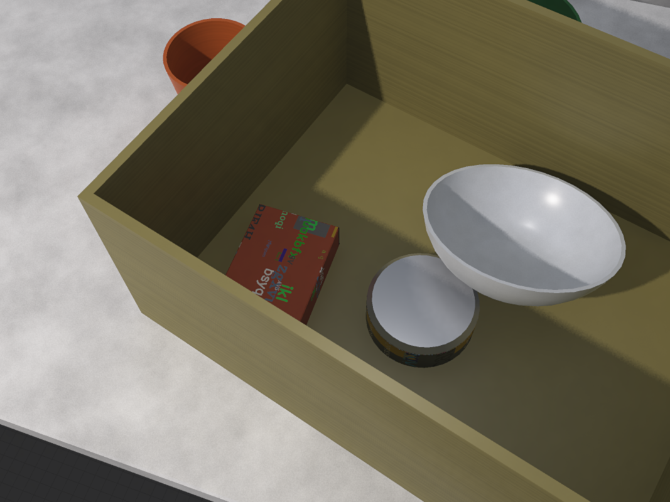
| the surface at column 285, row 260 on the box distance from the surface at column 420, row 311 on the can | 11.4 centimetres. |
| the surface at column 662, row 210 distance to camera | 61.2 centimetres. |
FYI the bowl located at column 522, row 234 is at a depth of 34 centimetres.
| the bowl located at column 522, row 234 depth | 34 centimetres. |
